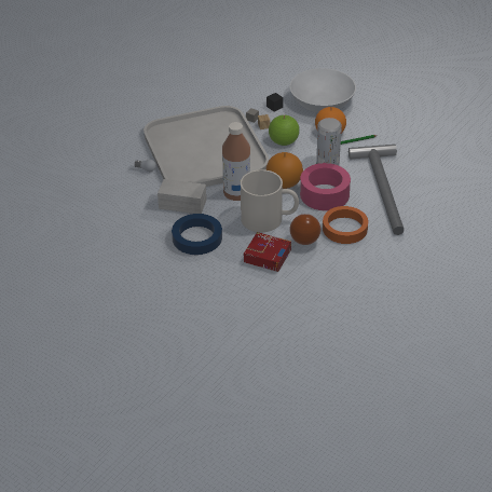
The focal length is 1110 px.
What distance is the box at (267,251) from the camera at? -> Roughly 7.6 feet.
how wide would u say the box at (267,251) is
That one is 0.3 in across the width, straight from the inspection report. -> 0.3 in can't be right. It looks like about 0.3 feet.
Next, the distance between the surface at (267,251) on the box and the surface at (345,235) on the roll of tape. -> Roughly 0.6 feet.
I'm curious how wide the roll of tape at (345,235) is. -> Roughly 0.3 feet.
